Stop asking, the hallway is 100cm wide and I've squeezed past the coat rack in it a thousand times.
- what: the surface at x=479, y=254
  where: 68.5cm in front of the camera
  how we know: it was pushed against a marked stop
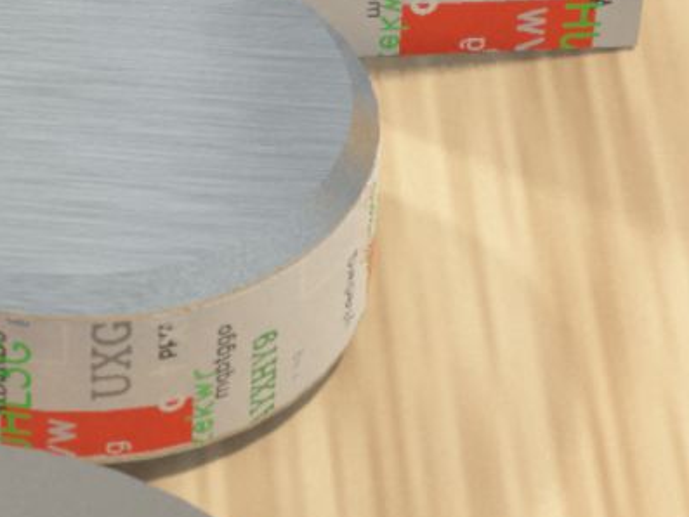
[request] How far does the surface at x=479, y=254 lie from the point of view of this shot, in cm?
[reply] 68.5 centimetres.
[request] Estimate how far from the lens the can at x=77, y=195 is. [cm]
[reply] Approximately 62.7 centimetres.
